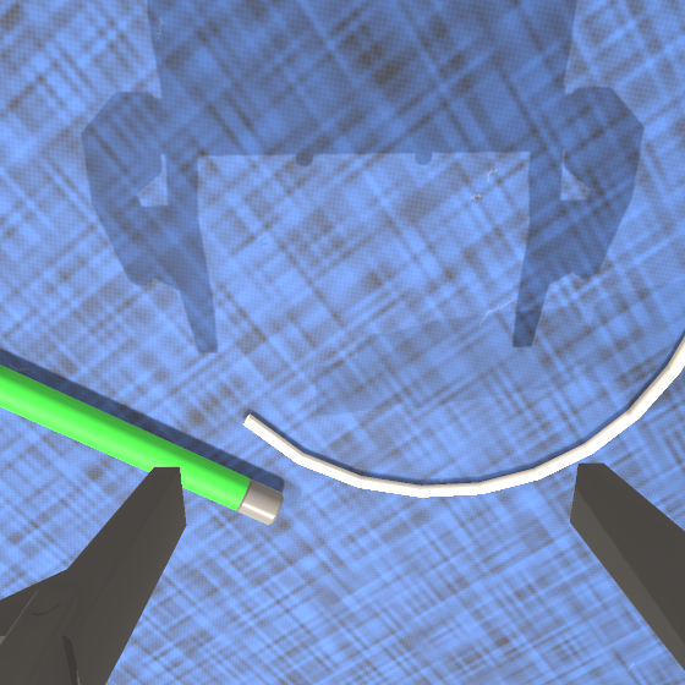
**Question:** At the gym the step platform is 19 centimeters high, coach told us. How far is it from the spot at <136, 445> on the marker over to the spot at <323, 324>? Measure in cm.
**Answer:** Around 8 centimeters.

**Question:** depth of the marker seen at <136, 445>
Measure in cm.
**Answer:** It's about 16.3 centimeters away.

